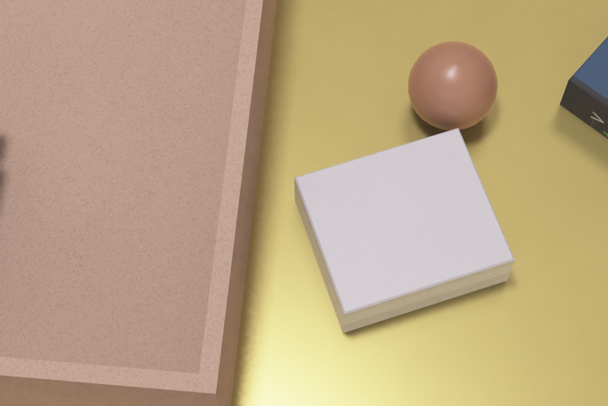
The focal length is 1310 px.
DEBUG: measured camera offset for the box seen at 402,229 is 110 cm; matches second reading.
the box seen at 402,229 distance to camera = 110 cm
